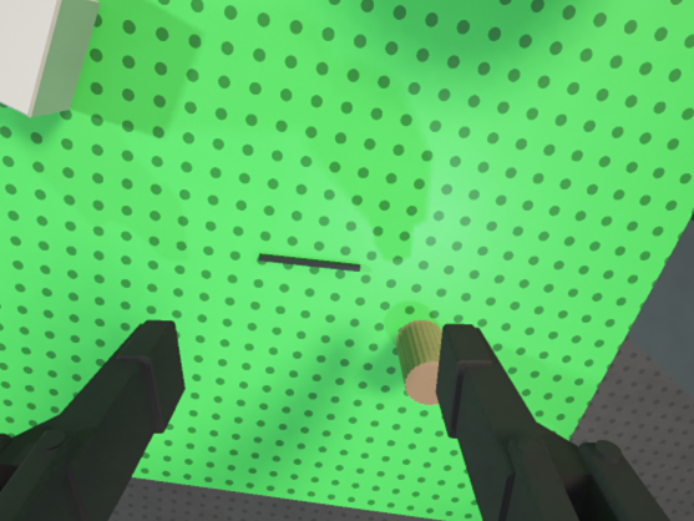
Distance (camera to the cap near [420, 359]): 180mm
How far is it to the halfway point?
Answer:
90mm
